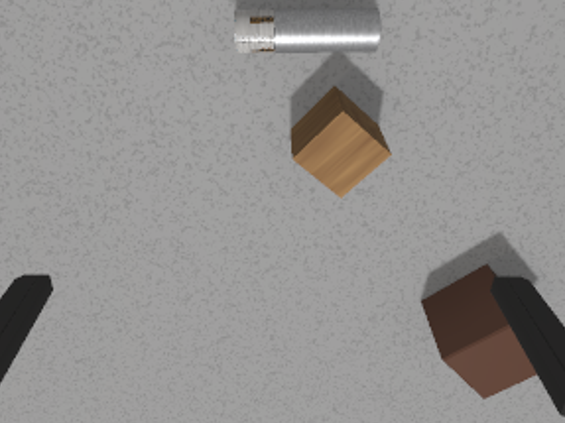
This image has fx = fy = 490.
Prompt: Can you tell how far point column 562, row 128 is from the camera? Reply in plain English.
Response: Relative to the camera, point column 562, row 128 sits at a depth of 285 mm.

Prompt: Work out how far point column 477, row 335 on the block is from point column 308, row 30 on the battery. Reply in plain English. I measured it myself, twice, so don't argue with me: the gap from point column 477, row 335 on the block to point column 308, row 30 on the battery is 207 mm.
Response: Between point column 477, row 335 on the block and point column 308, row 30 on the battery, the distance is 207 mm.

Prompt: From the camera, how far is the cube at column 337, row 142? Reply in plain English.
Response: In camera coordinates, the cube at column 337, row 142 has a depth of 244 mm.

